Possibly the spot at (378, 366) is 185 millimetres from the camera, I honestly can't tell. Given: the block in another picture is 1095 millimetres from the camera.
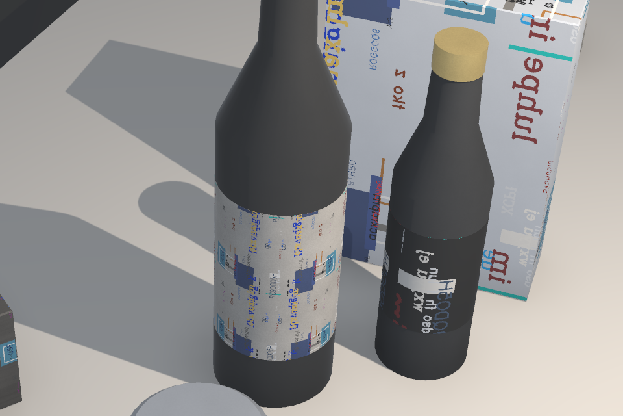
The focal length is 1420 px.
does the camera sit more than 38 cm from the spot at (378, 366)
Yes
